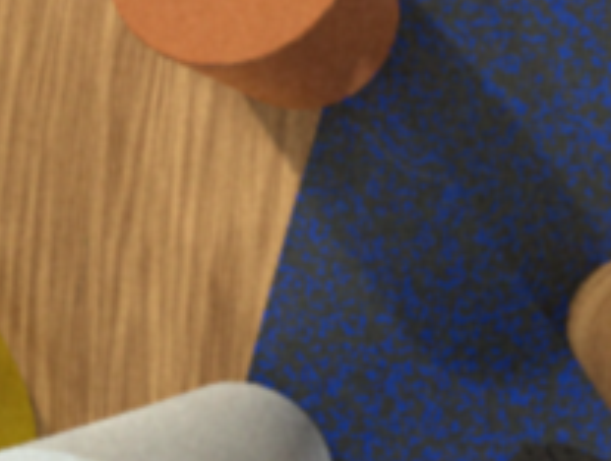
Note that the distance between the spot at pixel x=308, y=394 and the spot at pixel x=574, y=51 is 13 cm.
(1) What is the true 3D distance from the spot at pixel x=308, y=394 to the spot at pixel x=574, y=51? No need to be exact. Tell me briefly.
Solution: I get 13 cm.
